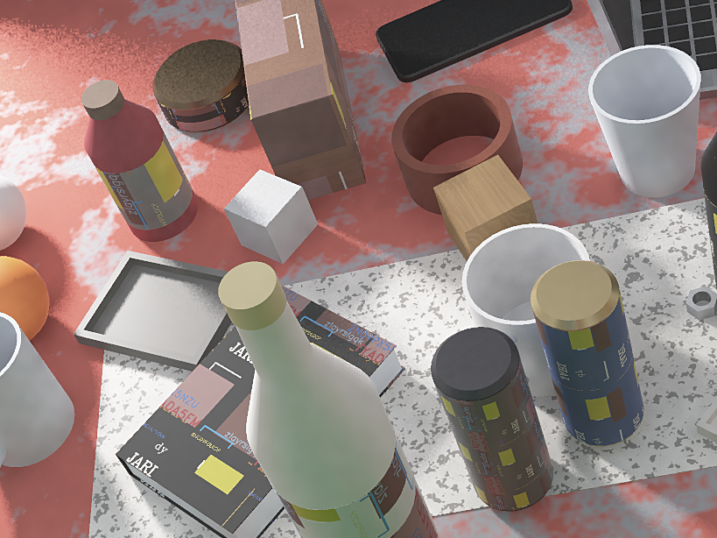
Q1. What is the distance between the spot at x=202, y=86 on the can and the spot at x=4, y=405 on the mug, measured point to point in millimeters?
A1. 351 millimetres

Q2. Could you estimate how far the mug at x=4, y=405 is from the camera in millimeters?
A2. 1042 millimetres

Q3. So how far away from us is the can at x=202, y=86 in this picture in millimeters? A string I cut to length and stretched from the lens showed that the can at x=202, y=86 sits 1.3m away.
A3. 1300 millimetres

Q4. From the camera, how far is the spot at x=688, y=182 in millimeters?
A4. 1134 millimetres

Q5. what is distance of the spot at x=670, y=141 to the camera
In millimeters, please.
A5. 1080 millimetres

